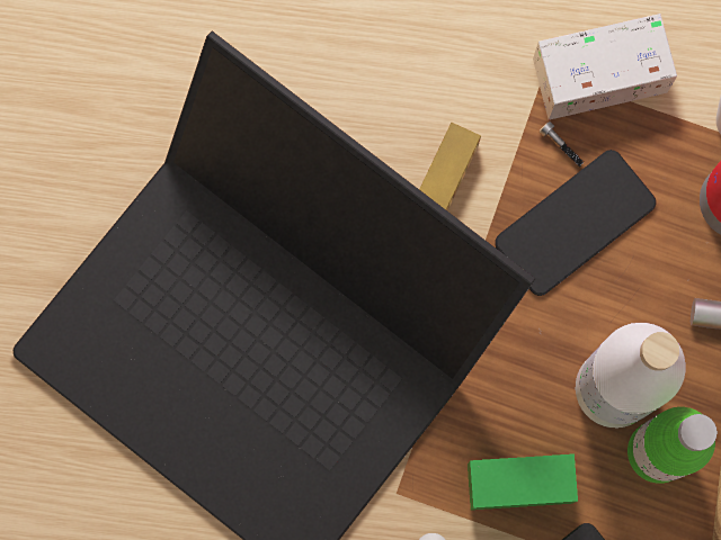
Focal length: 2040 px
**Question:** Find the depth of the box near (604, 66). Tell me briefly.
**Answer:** Roughly 1.93 m.

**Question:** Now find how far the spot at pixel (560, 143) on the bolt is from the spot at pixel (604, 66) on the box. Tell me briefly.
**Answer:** Straight line: 0.09 m.

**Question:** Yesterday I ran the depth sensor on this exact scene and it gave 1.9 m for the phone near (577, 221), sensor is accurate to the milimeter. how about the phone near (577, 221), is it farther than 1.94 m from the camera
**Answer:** no

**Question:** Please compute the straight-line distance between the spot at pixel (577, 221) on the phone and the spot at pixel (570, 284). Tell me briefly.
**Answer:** Straight line: 0.06 m.

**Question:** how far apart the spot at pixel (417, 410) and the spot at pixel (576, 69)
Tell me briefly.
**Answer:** Straight line: 0.34 m.

